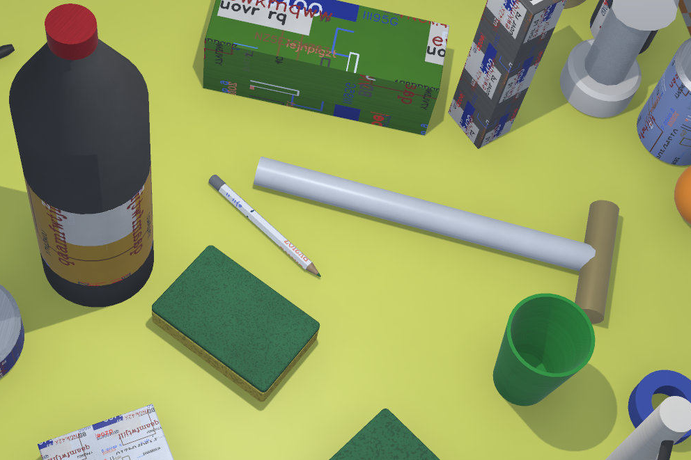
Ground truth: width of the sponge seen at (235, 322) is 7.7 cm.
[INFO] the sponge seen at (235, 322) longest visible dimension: 11.7 cm.
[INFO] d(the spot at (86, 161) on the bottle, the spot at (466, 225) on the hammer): 36.6 cm.
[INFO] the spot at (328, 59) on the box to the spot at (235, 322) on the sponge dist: 24.2 cm.
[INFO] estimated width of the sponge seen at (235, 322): 7.7 cm.
